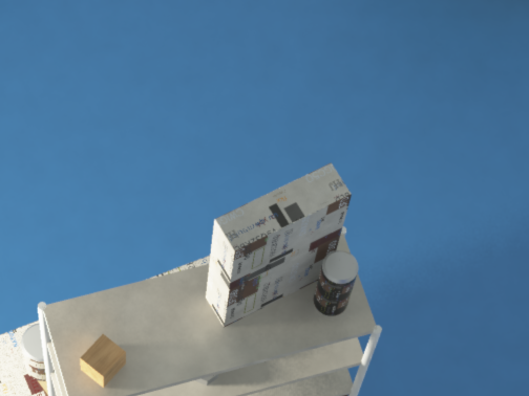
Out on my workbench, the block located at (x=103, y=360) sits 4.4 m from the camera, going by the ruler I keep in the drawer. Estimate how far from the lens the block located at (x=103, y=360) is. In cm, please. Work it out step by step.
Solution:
Depth ≈ 440.0 cm (as stated)
Answer: 440.0 cm
